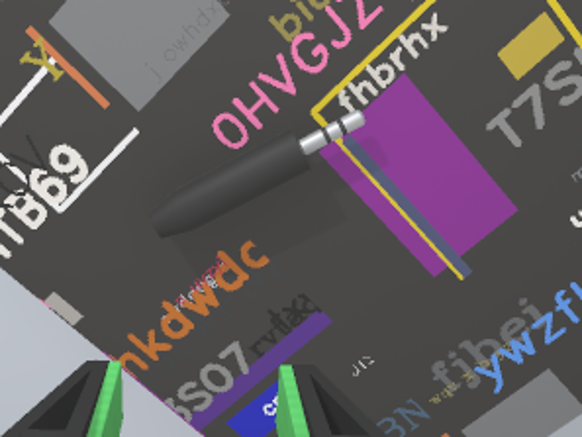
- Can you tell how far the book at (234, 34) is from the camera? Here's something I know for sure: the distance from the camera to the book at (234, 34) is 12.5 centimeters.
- 12.5 centimeters from the camera.
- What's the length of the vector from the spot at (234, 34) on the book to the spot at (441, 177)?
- 5.4 centimeters
